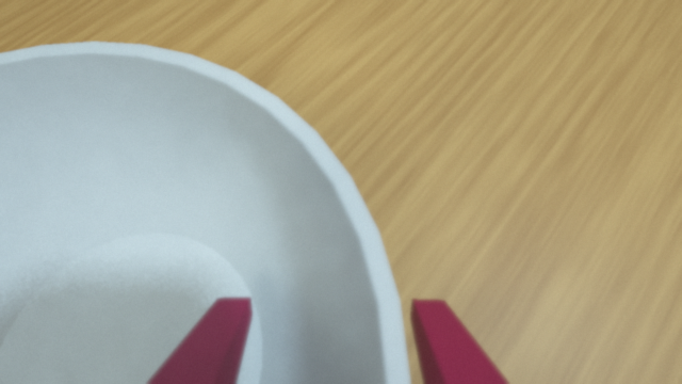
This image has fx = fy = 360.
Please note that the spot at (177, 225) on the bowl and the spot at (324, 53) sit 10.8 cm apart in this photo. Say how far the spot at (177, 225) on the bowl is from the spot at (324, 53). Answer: 10.8 cm
